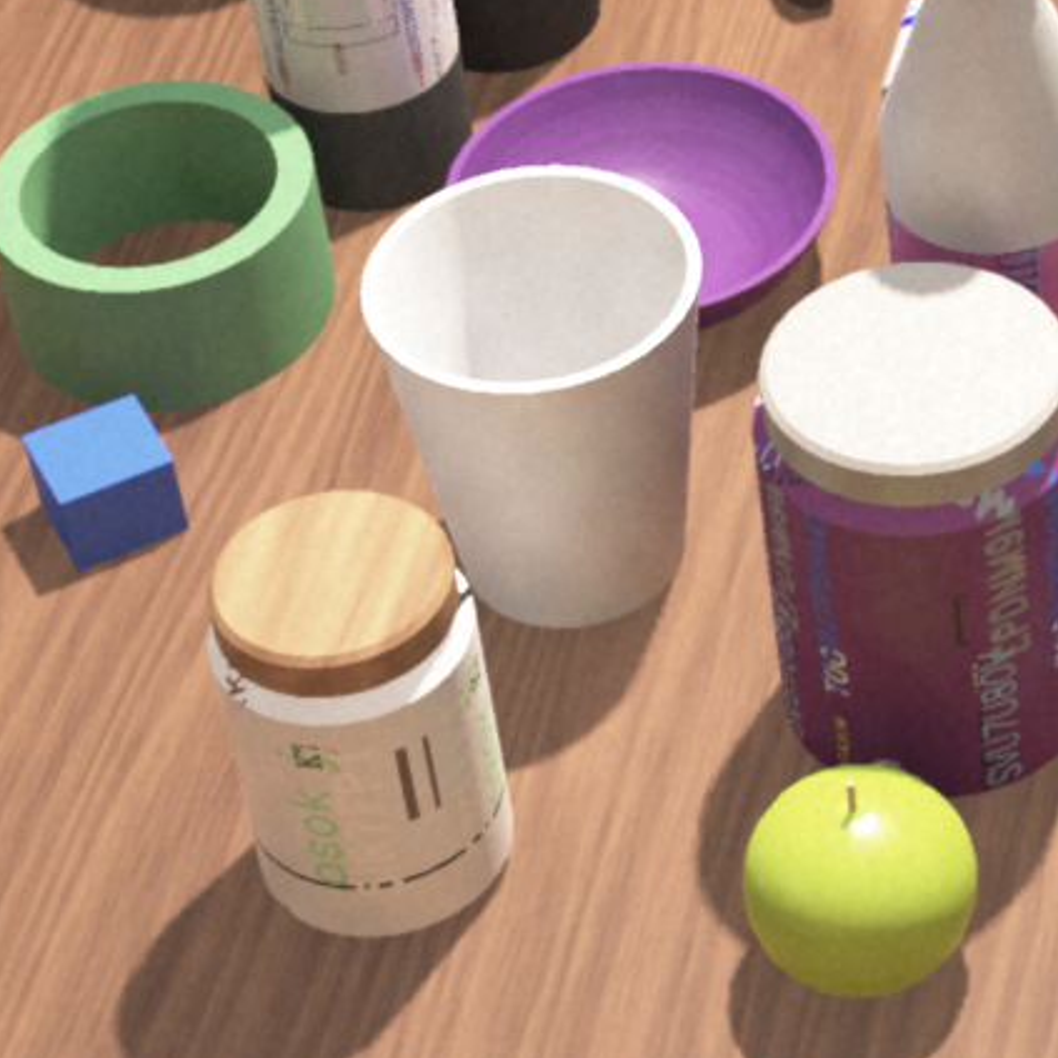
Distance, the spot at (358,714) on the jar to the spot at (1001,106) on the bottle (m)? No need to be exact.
0.23
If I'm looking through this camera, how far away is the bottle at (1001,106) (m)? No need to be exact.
1.14
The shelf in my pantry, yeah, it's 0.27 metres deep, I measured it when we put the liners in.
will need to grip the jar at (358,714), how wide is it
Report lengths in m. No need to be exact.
0.07
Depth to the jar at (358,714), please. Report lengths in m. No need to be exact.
1.09
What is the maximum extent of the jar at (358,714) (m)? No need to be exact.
0.12
